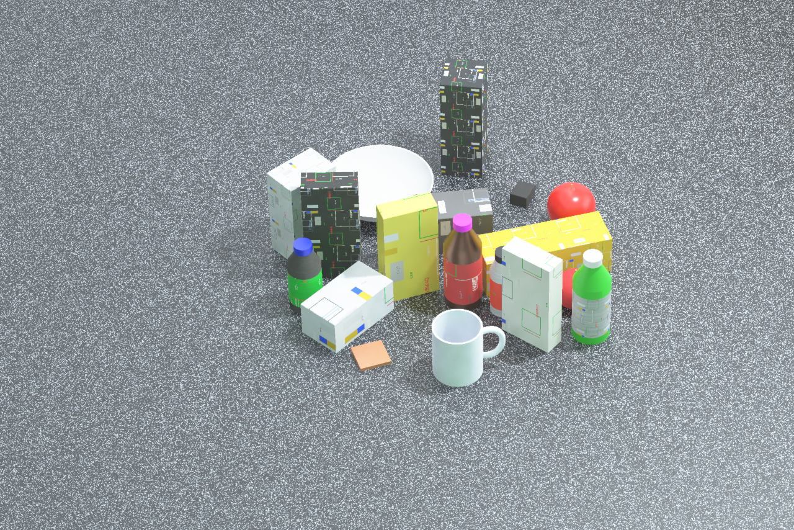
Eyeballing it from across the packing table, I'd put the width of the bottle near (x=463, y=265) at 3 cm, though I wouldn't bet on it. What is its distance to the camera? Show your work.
Real size ≈ 6.1 cm
Edge pixels: (443, 262), (482, 262)
Apparent size = 482 - 443 = 39 px
Focal length ≈ 2810 px
Depth = focal length * real size / apparent size = 2810 * 6.1 / 39 = 439.5 cm
